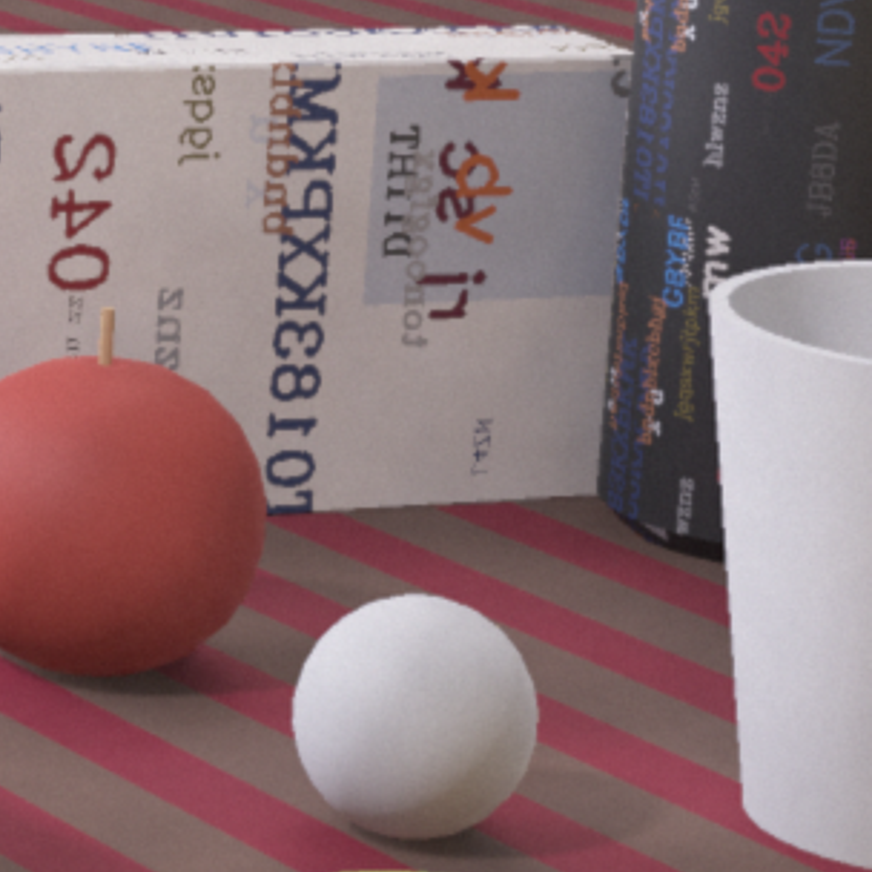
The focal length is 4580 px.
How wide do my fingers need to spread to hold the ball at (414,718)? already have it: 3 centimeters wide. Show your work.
Actual size = 3.0 cm (given)
Answer: 3.0 cm
